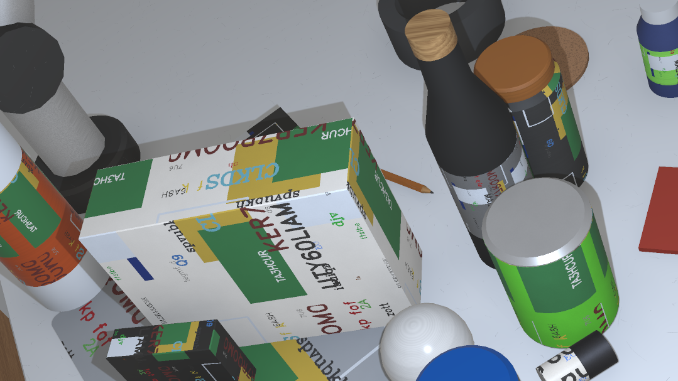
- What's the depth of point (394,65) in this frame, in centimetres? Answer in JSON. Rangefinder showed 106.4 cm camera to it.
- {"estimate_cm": 106.4}
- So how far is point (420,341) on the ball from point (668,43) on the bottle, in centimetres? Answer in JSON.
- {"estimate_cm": 31}
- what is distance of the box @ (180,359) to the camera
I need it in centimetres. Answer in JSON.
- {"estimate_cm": 84}
